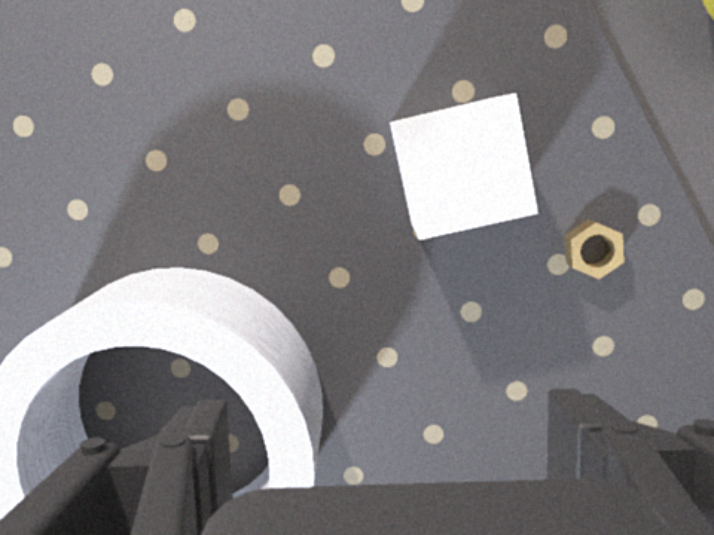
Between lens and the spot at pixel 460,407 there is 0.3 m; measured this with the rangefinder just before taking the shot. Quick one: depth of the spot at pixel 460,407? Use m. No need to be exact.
0.3 m.

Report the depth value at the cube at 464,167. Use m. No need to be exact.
0.24 m.

